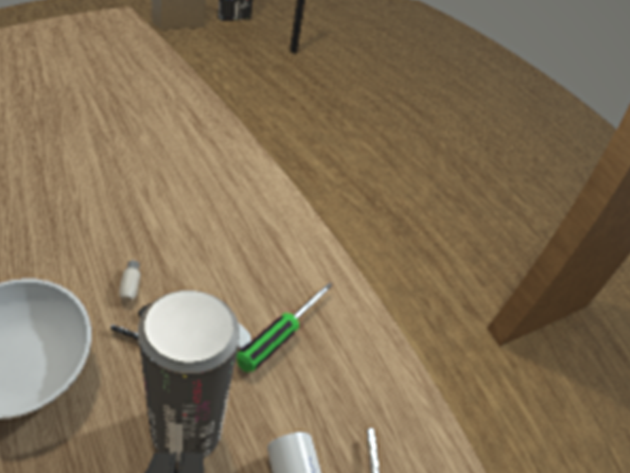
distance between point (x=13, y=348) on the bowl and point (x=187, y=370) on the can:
8.6 inches
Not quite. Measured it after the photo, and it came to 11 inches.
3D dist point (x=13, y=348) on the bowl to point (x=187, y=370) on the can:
11 inches
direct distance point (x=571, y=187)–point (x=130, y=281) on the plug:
132.8 inches
